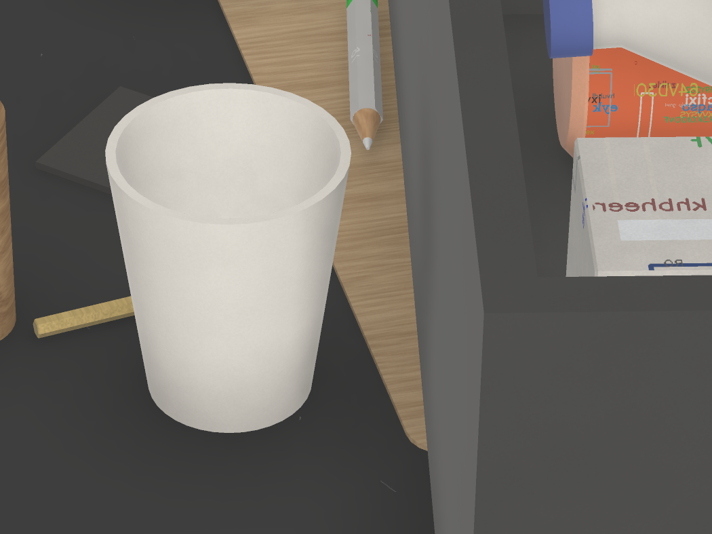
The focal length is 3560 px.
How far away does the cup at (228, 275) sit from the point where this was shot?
102.3 cm.
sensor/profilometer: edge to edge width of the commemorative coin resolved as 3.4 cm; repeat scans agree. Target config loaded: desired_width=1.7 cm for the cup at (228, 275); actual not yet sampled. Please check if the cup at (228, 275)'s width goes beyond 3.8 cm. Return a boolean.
True
